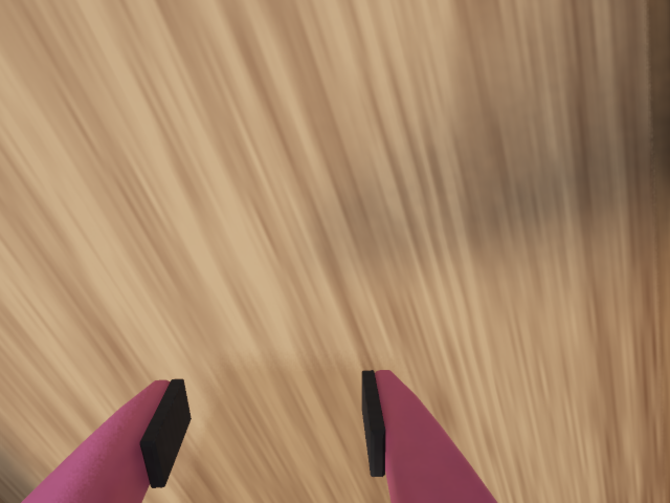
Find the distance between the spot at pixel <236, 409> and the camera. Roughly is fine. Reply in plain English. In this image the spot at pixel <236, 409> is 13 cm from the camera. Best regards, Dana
The range from the camera to the spot at pixel <236, 409> is 13 cm.
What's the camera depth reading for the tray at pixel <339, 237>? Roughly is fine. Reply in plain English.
The camera sees the tray at pixel <339, 237> at a depth of 11 cm.
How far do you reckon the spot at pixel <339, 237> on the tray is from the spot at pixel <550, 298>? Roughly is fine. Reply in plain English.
The direct distance between the spot at pixel <339, 237> on the tray and the spot at pixel <550, 298> works out to 6 cm.
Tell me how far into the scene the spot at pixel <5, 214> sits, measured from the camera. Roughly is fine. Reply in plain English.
The distance from the camera to the spot at pixel <5, 214> is 10 cm.
